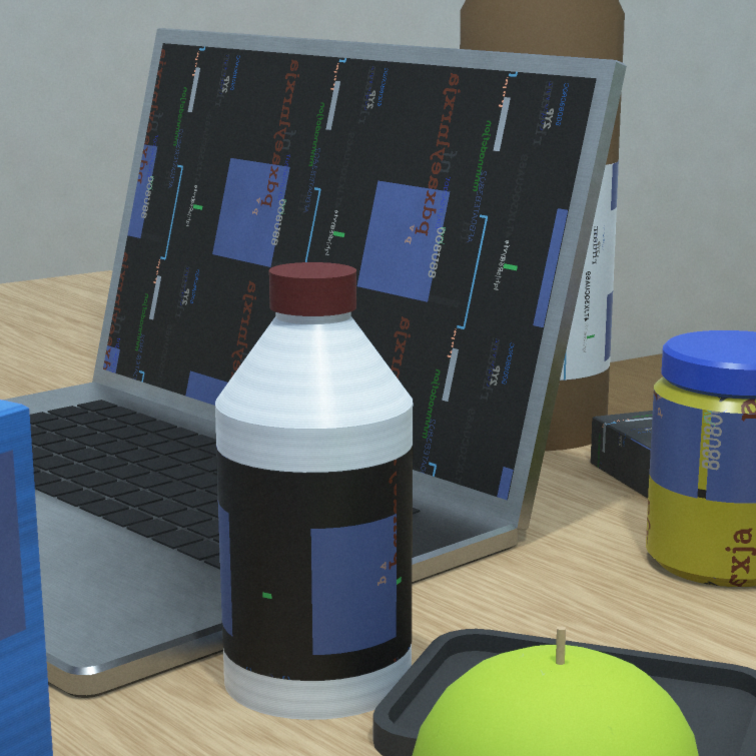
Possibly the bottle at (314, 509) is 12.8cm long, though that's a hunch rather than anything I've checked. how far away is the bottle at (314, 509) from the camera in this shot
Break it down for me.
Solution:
Actual span ~ 16.0 cm
Opposite edges: (313, 262), (313, 719)
Span in the image = 719 - 262 = 457 px
Focal length ~ 1580 px
Depth = focal length * actual span / span in the image = 1580 * 16.0 / 457 = 55.3 cm
